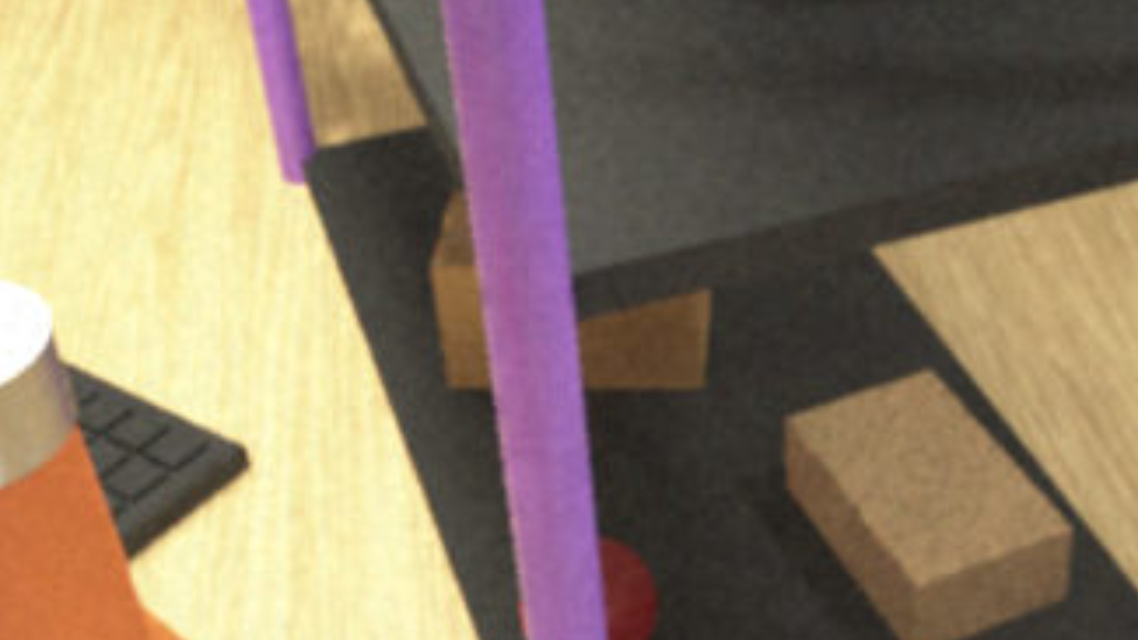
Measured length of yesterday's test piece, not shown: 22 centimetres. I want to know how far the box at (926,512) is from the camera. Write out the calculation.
True span ≈ 9.5 cm
Opposite edges: (849, 399), (1009, 616)
Apparent span = √((1009 − 849)² + (616 − 399)²) = 270 px
Focal length ≈ 1900 px
Depth = focal length × true span / apparent span = 1900 × 9.5 / 270 = 66.9 cm
